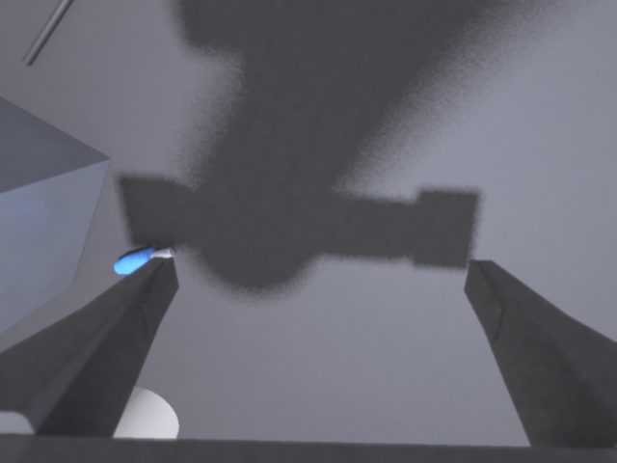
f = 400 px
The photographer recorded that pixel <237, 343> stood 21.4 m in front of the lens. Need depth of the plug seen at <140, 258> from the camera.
Roughly 19.3 cm
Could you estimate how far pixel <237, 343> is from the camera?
That 21.4 m doesn't fit this picture. I'd estimate 21.4 cm.
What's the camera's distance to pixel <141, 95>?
Roughly 17.3 cm
